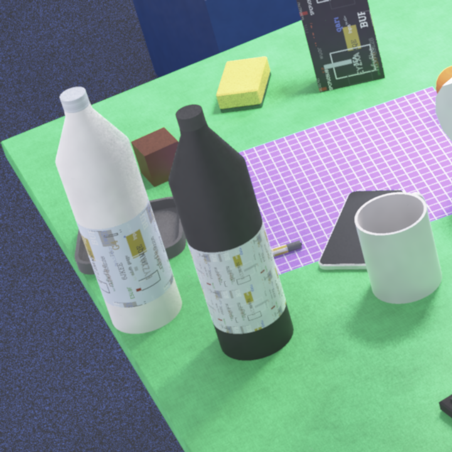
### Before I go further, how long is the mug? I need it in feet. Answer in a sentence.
Along its longest axis, the mug measures 0.4 ft.

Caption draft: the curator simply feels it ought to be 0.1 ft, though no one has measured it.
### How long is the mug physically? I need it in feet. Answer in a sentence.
The span of the mug along its longest direction is 0.4 ft.

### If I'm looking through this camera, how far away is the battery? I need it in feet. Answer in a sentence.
The camera is separated from the battery by 7.4 ft.

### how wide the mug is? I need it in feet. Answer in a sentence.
Width-wise, the mug comes in at 0.3 ft.

